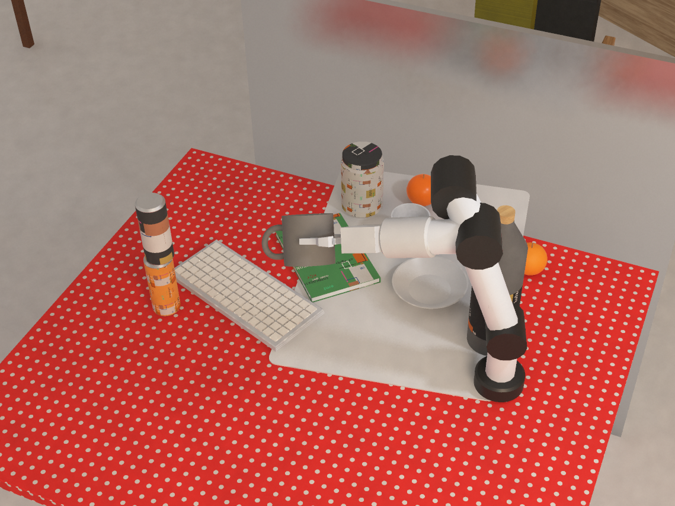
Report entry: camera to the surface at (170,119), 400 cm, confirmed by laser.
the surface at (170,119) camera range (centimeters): 400
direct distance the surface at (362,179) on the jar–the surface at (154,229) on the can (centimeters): 47
